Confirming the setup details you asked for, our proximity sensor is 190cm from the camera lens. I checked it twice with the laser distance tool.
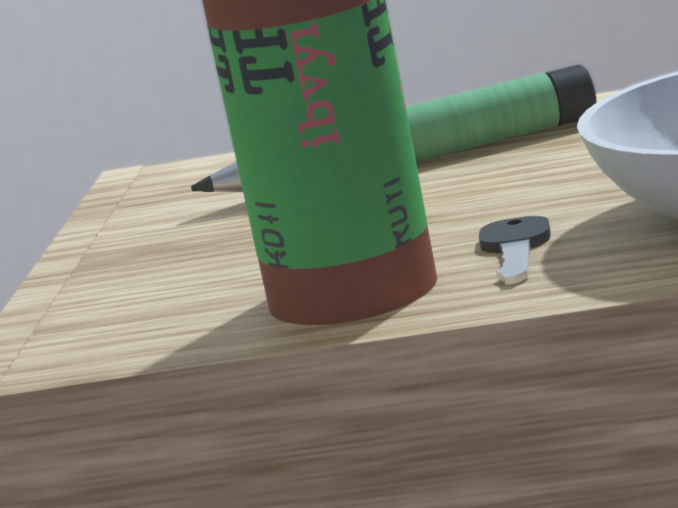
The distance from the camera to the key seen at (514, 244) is 51.8cm.
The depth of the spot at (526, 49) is 473.3cm.
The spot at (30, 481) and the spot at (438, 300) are 11cm apart.
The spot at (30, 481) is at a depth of 49.9cm.
